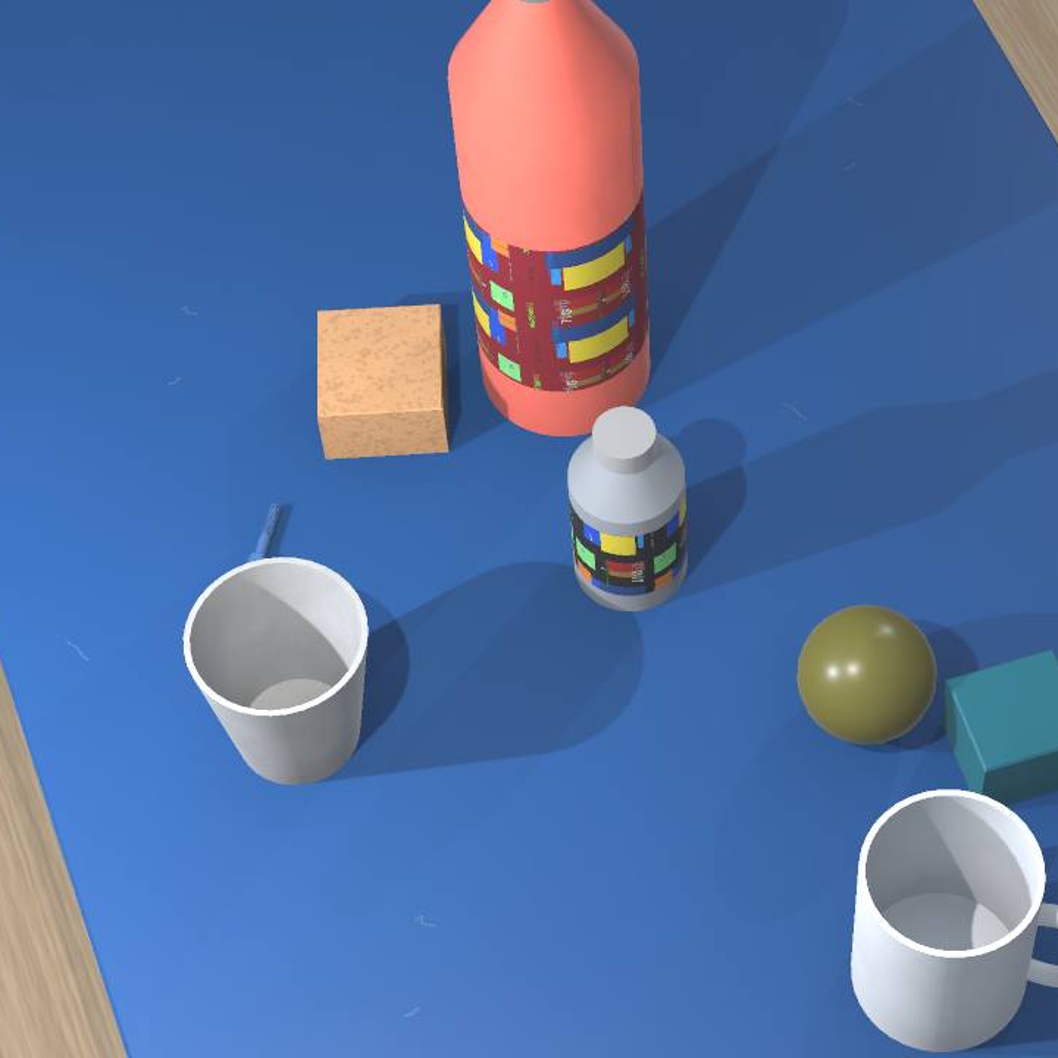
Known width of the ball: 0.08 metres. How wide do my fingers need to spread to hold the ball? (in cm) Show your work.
True size ≈ 8.0 cm (your figure)
There's nothing to calculate: the width is 8.0 cm.
